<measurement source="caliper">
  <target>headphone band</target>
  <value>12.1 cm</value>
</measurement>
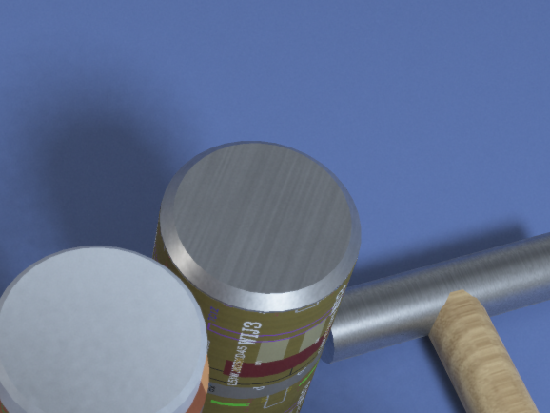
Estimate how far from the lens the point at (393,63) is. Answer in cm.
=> The camera is 68.7 centimeters from the point at (393,63).
